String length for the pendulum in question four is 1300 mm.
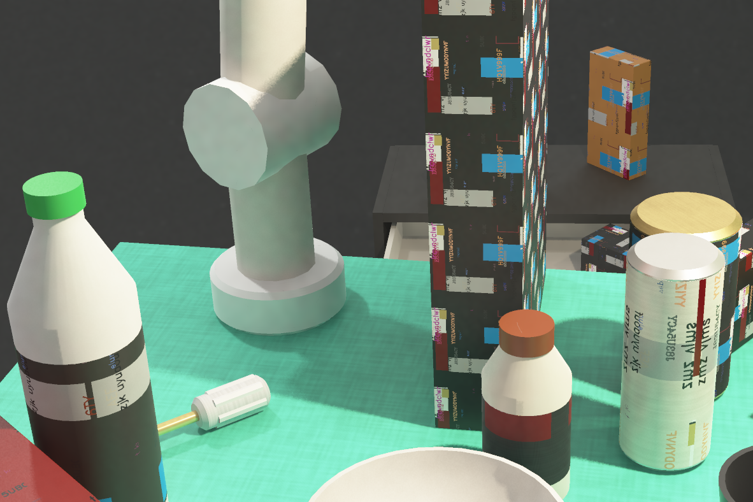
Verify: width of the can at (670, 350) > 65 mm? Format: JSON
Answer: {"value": false}
